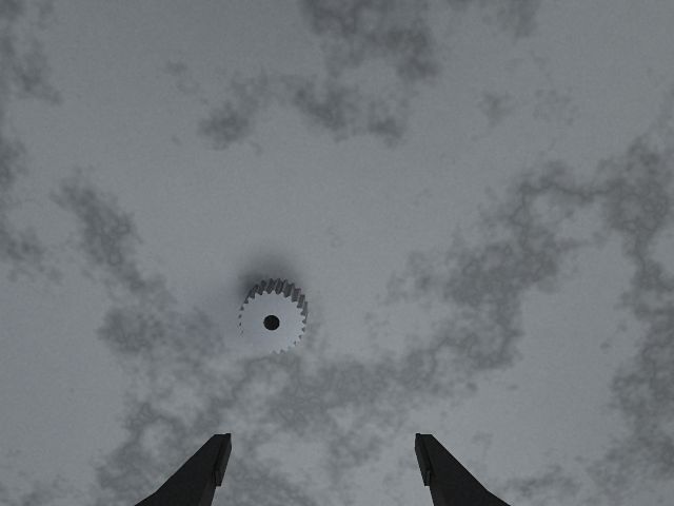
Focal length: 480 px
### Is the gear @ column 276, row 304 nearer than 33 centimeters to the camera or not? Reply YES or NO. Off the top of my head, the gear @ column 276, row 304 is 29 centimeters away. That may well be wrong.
YES.

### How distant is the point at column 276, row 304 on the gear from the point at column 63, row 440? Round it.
Roughly 16 centimeters.

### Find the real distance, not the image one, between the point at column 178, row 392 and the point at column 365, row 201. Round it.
Roughly 15 centimeters.

